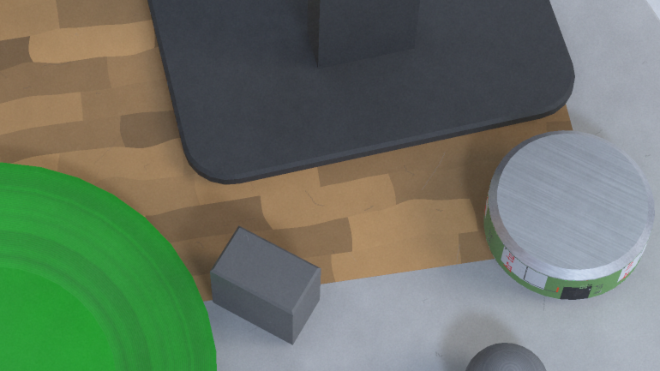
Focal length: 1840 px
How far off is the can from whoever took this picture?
93.8 centimeters
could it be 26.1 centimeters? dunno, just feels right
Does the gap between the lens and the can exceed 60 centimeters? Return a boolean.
true
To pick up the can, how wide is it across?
8.4 centimeters
